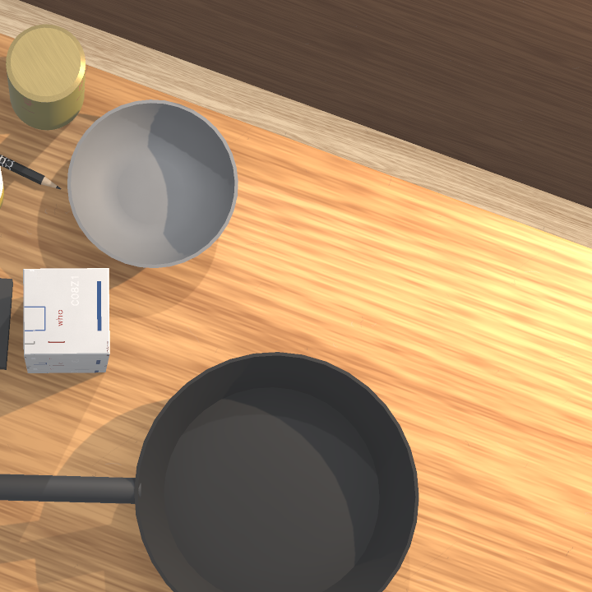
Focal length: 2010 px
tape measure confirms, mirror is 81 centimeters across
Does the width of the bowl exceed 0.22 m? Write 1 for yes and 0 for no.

0

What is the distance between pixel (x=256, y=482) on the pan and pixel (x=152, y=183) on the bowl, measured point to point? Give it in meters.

0.28 m

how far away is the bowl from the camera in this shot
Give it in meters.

1.77 m

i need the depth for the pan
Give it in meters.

1.74 m

